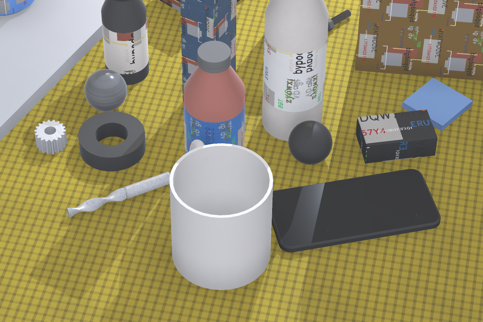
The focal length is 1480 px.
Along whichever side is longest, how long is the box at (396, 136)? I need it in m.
Maybe 0.08 metres.
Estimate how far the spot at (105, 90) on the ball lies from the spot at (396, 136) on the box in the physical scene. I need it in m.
Estimated: 0.29 metres.
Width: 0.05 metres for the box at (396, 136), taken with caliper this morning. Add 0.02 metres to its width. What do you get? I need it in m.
Going by the figure you gave, it's 0.07 metres.
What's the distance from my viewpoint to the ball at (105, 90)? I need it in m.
It's 1.56 metres away.
